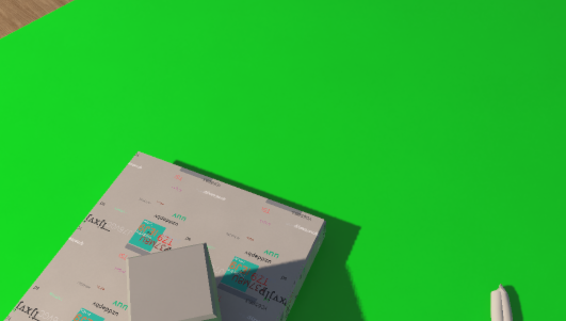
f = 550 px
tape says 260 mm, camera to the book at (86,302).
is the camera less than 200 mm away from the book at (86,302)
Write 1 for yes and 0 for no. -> 0
